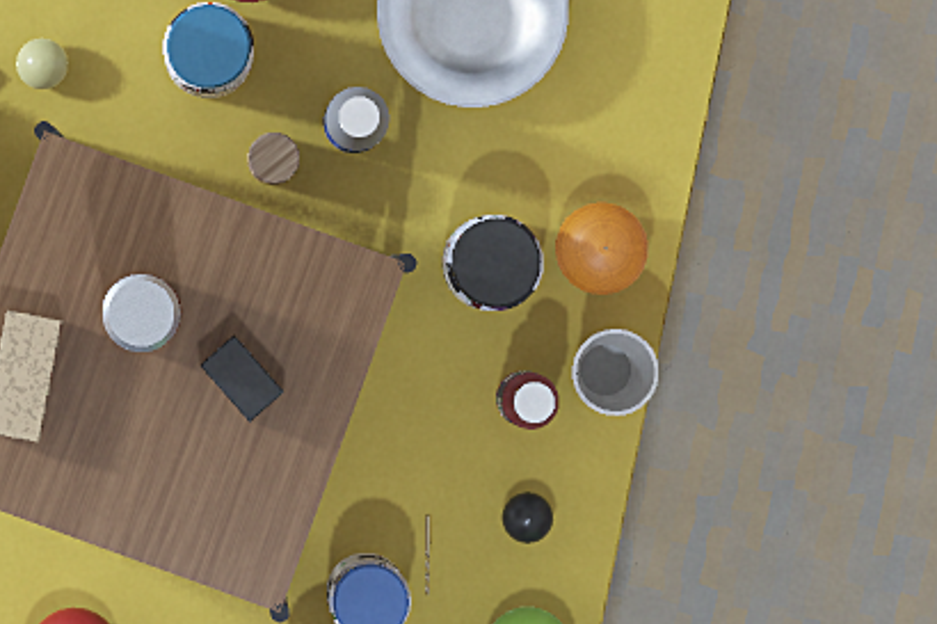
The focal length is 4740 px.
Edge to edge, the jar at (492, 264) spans 0.07 m.
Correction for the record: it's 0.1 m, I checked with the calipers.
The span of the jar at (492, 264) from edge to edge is 0.1 m.
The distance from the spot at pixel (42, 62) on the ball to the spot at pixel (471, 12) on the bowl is 0.45 m.
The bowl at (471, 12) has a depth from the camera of 4.96 m.
